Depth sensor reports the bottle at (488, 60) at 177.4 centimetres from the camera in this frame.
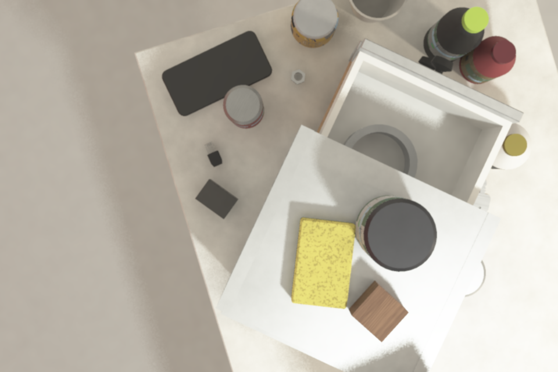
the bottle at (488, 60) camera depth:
177.4 centimetres
